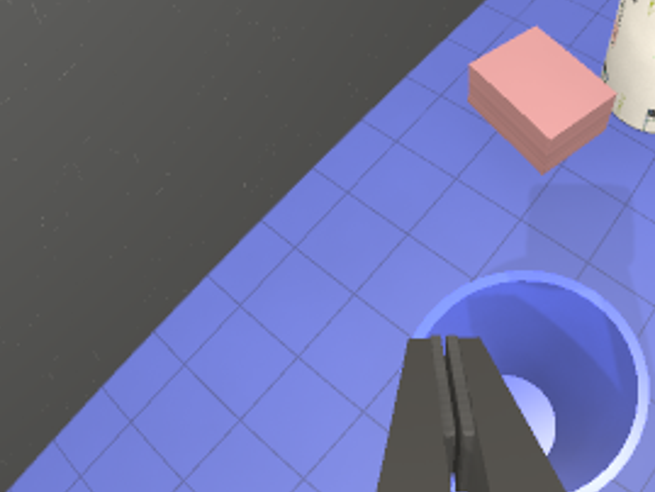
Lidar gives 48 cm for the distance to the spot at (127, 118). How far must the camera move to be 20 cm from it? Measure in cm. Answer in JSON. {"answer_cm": 28}
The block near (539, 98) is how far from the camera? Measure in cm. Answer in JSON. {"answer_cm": 22.4}
